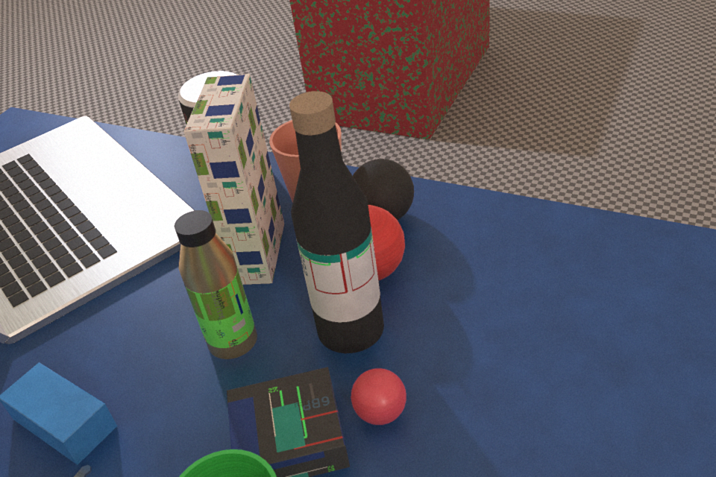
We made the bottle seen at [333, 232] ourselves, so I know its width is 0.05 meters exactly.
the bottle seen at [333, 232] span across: 0.05 meters
